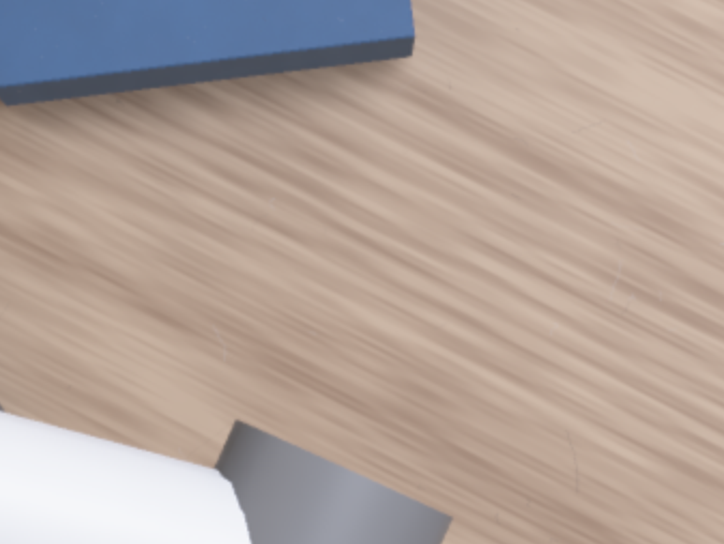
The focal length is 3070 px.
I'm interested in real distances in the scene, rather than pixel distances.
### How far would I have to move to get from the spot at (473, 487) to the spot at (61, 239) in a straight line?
8.5 inches.

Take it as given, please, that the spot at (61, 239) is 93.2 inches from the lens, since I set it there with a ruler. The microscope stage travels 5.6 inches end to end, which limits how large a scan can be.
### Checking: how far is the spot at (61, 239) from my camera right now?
93.2 inches.

